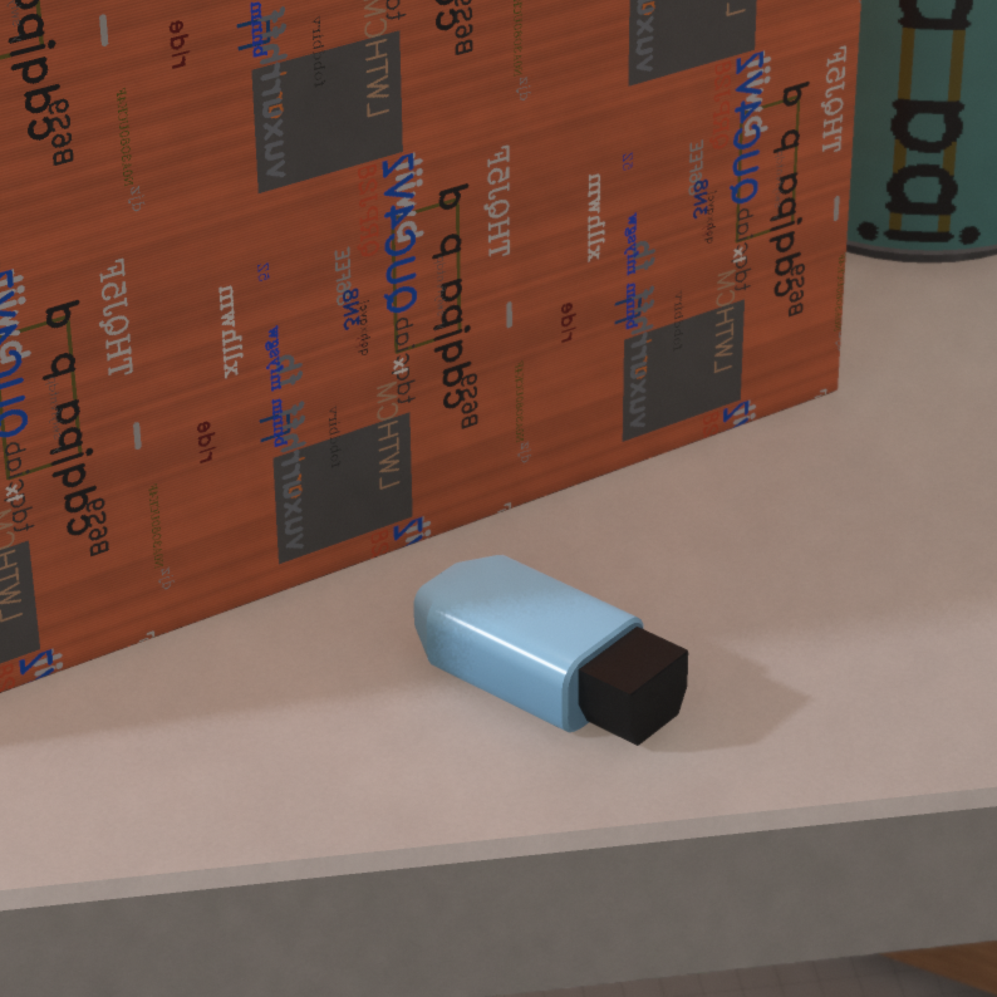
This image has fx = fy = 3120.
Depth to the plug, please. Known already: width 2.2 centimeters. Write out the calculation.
Actual span = 2.2 cm, as given
Endpoints: (521, 709), (577, 590)
Span in pixels = sqrt((577 - 521)^2 + (709 - 590)^2) = 132 px
Depth = focal length * actual span / span in pixels = 3120 * 2.2 / 132 = 52.0 cm
